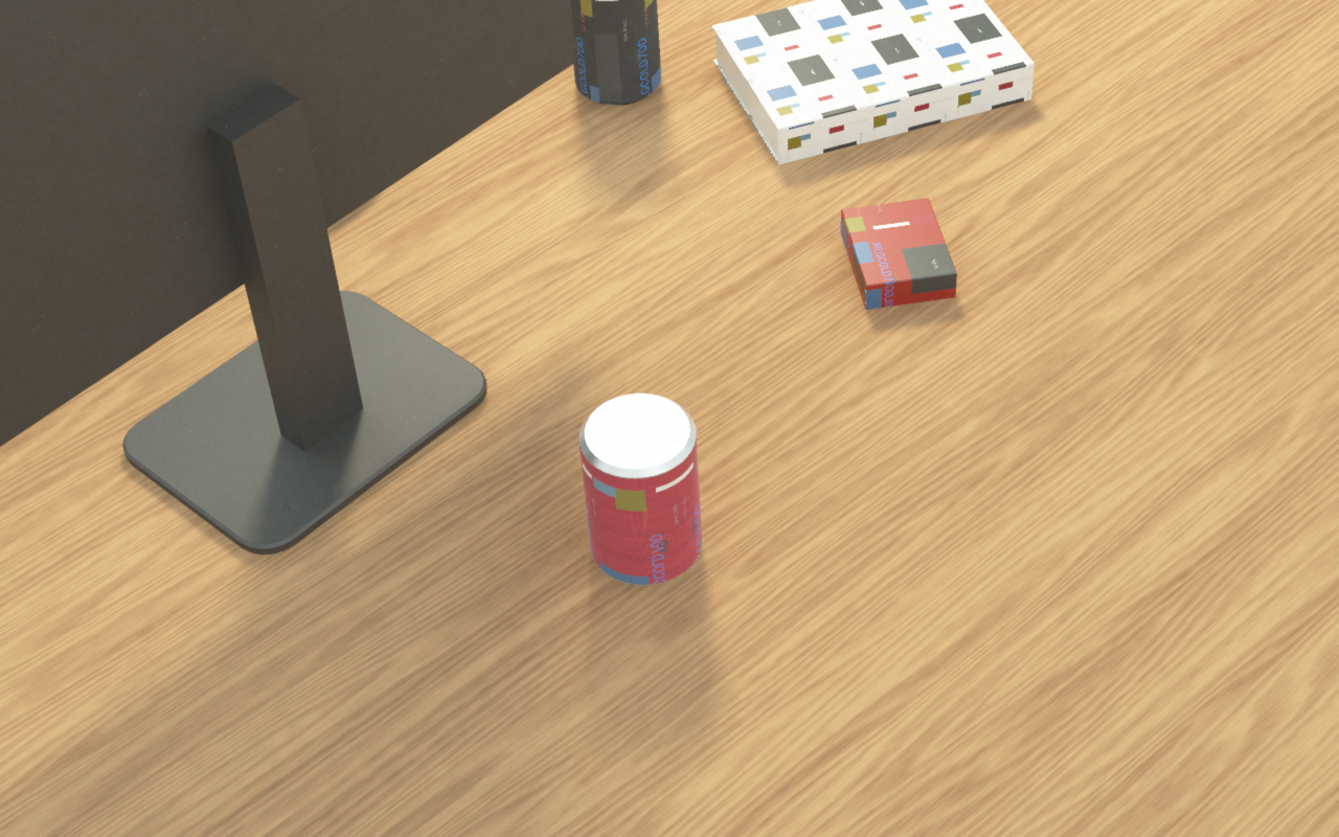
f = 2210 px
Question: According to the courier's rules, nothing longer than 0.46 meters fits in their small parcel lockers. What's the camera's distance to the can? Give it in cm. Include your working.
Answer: Physical size ~ 7.1 cm
Endpoints: (585, 493), (698, 486)
Size in pixels = sqrt((698 - 585)**2 + (493 - 486)**2) = 113 px
Depth = focal length * physical size / size in pixels = 2210 * 7.1 / 113 = 138.9 cm
